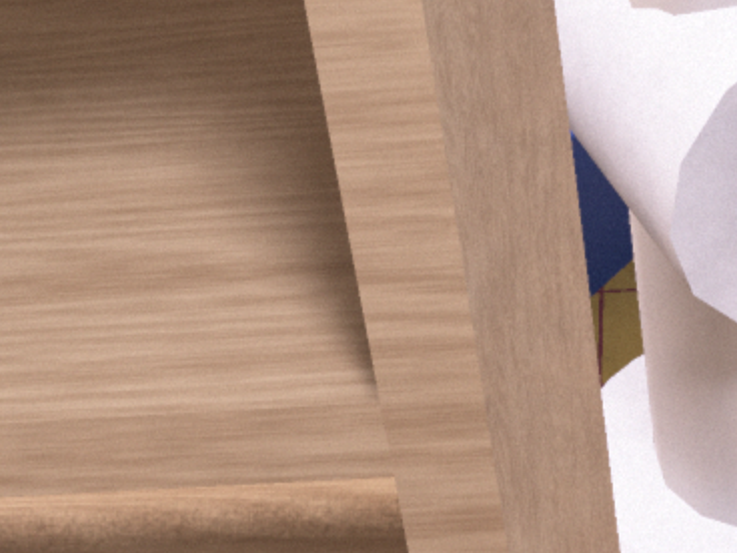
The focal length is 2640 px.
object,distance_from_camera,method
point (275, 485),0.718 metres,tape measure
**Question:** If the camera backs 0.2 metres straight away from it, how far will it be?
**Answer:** 0.918 metres

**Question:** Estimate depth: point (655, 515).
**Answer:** 0.922 metres

